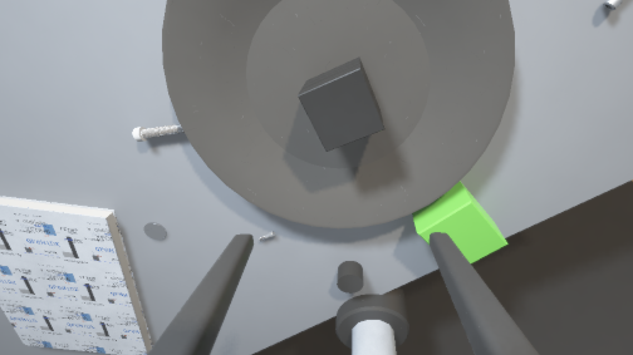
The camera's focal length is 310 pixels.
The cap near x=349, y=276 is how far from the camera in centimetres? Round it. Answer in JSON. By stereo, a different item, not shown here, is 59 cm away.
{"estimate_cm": 33}
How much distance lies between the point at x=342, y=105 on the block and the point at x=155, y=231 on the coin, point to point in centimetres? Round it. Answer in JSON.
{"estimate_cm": 26}
